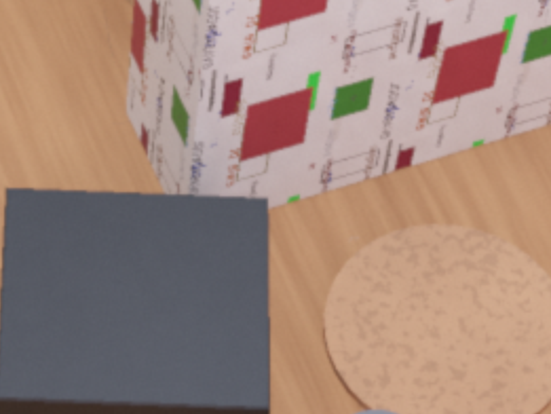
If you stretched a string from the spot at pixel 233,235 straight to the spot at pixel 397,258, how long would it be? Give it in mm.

~95 mm.

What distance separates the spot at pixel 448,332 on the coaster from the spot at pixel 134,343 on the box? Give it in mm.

~140 mm.

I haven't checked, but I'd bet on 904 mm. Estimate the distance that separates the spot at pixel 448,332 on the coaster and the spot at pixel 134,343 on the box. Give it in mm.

~140 mm.

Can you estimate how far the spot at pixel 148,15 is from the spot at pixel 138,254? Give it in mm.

~95 mm.

